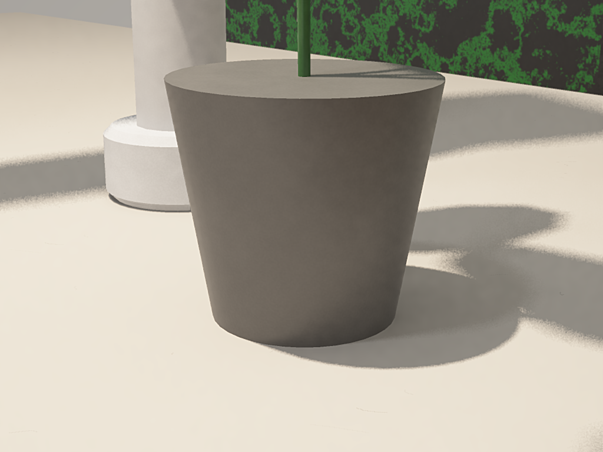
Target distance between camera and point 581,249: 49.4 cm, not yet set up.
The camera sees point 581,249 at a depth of 39.7 cm.
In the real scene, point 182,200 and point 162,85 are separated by 5.4 cm, point to point.
